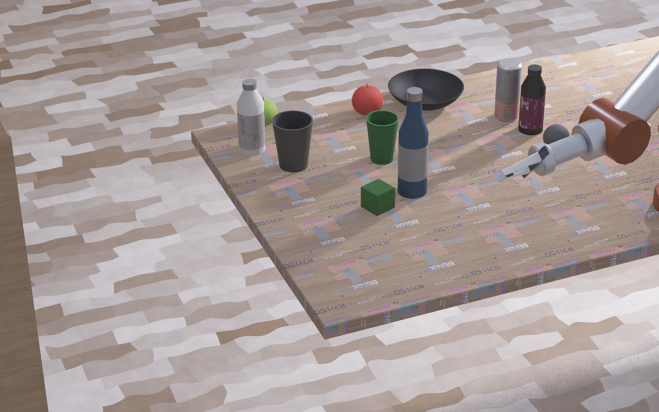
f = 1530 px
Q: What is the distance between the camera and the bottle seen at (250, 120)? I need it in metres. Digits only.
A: 3.19
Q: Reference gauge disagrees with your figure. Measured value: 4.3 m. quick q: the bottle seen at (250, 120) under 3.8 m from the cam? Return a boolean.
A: False
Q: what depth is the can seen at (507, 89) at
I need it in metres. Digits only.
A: 4.46
